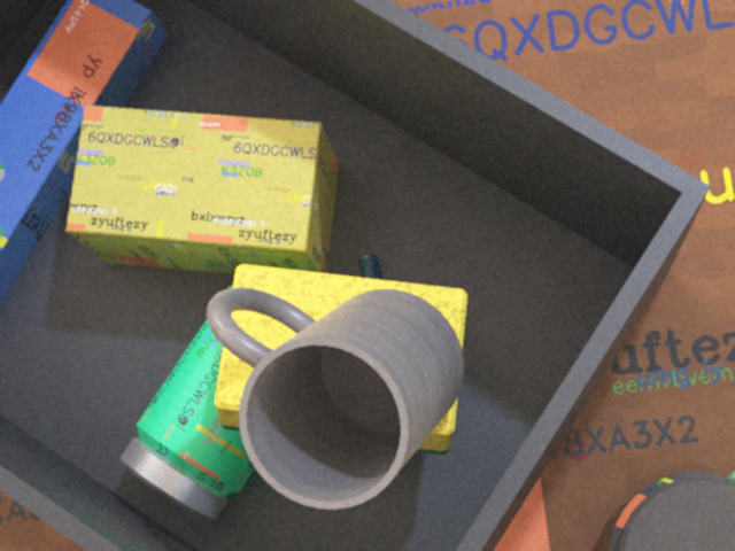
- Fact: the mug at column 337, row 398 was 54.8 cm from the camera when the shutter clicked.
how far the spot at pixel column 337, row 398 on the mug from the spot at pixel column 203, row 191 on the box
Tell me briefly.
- I get 11.2 cm.
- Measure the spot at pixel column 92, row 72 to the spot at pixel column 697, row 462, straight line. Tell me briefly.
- Straight line: 31.4 cm.
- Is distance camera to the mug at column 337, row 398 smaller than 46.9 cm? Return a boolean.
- false
